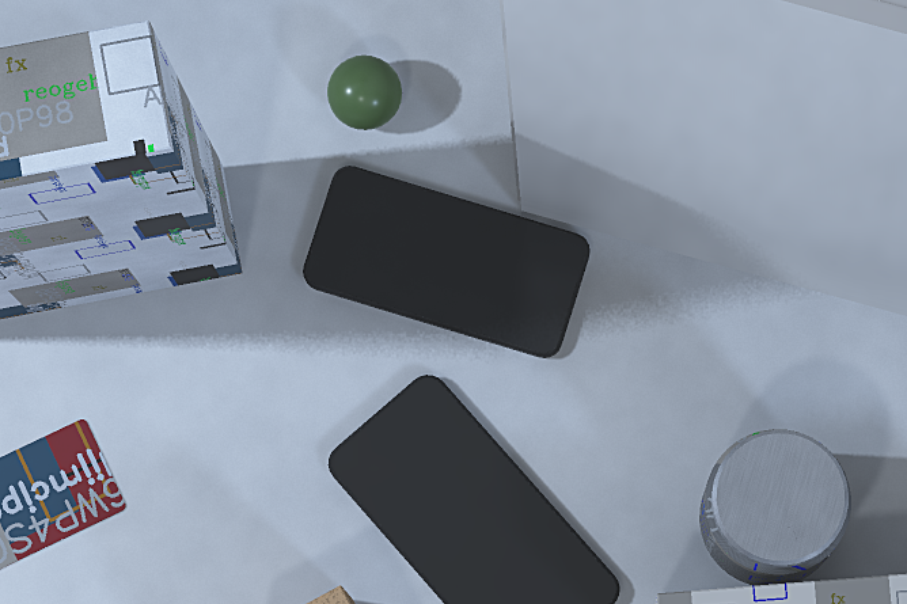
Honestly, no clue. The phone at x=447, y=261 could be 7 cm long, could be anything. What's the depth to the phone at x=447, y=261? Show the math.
True size ≈ 14.3 cm
Endpoints: (318, 222), (575, 300)
Size in pixels = √((575 - 318)² + (300 - 222)²) = 269 px
Focal length ≈ 3060 px
Depth = focal length × true size / size in pixels = 3060 × 14.3 / 269 = 162.7 cm
